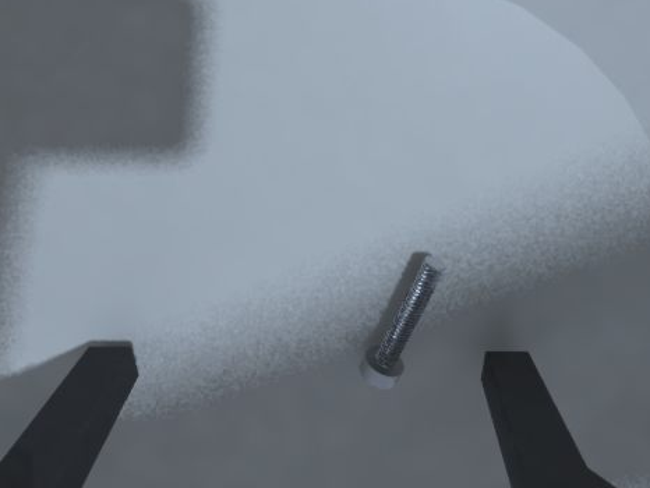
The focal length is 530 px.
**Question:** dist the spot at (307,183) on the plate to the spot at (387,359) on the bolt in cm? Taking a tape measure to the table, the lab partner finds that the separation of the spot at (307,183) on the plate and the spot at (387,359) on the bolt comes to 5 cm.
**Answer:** 5 cm.

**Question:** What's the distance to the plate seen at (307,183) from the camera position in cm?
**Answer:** Roughly 11.9 cm.

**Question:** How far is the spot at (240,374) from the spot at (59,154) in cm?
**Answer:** Roughly 7.3 cm.

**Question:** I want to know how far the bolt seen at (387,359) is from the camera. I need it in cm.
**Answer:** Roughly 13.5 cm.

